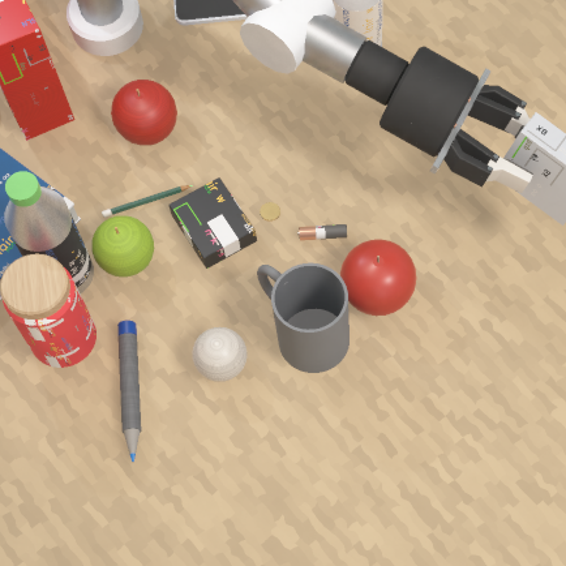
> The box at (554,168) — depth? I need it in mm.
1159 mm
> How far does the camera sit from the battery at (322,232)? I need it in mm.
1350 mm
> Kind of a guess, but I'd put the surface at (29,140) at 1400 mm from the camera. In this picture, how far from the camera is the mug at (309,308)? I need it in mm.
1321 mm
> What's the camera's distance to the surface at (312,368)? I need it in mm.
1284 mm
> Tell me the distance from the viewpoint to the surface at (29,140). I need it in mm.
1437 mm
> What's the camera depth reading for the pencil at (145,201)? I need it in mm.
1387 mm
